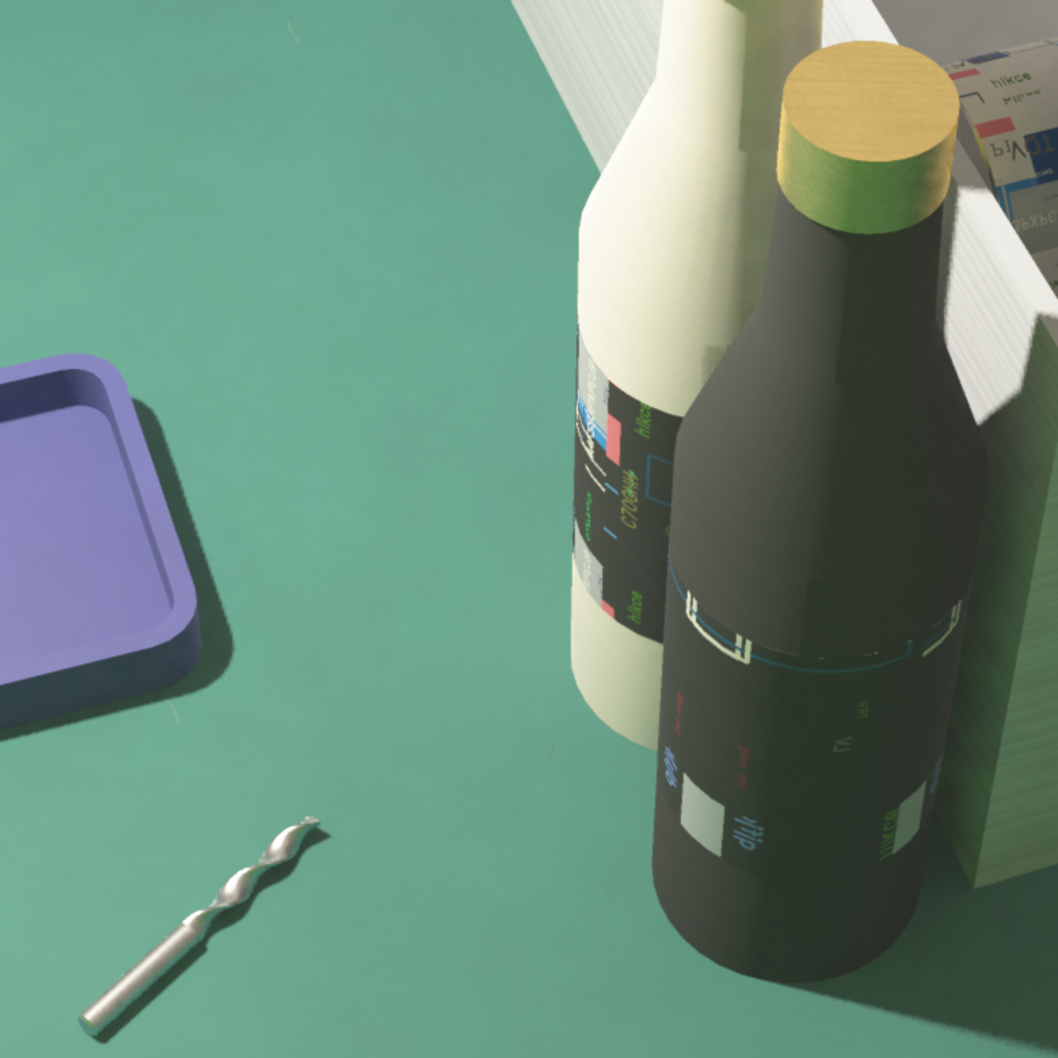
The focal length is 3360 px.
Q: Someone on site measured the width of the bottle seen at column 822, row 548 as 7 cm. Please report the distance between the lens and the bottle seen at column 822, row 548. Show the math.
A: Physical size ~ 7.0 cm (as stated)
Edge pixels: (672, 500), (981, 522)
Size in the image = sqrt((981 - 672)**2 + (522 - 500)**2) = 310 px
Distance from the camera = focal length * physical size / size in the image = 3360 * 7.0 / 310 = 75.9 cm
